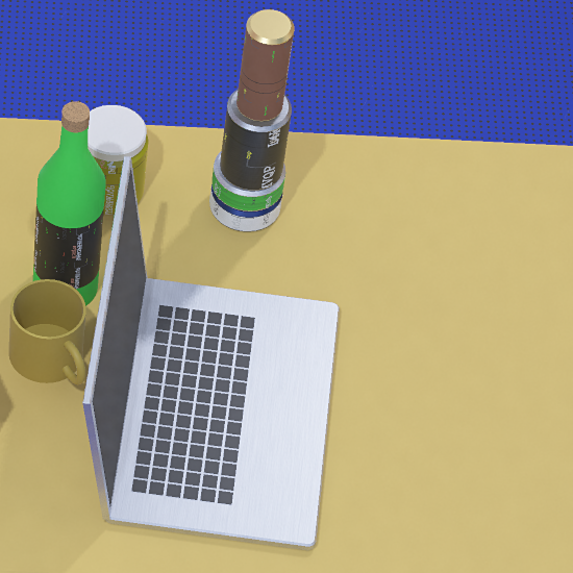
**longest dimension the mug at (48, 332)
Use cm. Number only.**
12

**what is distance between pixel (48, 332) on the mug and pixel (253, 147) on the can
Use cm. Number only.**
32

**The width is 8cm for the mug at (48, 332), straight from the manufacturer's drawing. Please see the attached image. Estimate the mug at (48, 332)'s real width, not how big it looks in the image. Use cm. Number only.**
8

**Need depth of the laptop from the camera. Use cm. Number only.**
308

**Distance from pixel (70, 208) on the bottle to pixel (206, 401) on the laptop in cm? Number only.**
26

